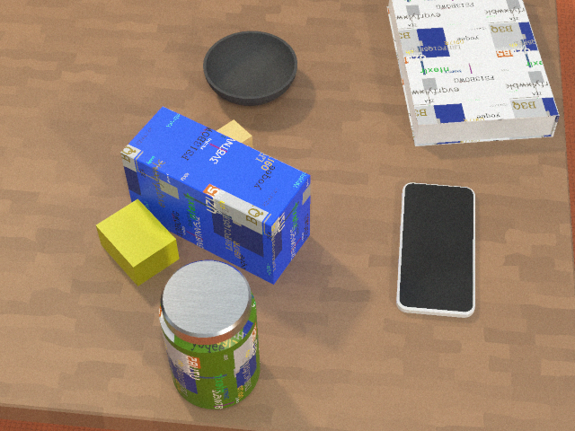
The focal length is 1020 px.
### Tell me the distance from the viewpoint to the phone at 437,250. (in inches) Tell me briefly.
36.4 inches, roughly.

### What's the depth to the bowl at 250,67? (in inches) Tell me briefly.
Roughly 42.1 inches from the viewpoint.

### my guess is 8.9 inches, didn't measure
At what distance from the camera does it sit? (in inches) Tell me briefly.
42.1 inches.

